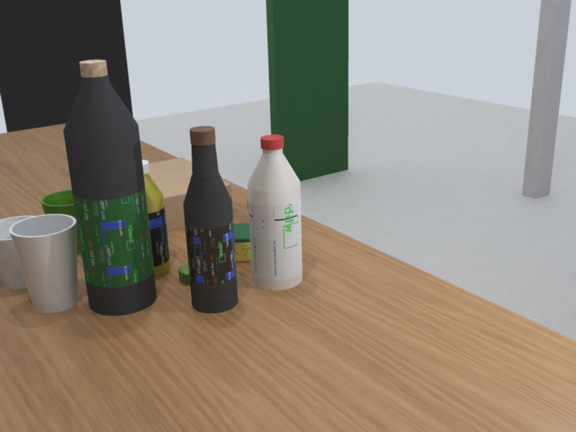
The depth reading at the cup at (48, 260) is 83.7 centimeters.
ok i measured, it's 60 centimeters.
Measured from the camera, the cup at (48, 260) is 60 centimeters away.
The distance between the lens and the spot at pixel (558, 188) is 271.5 centimeters.
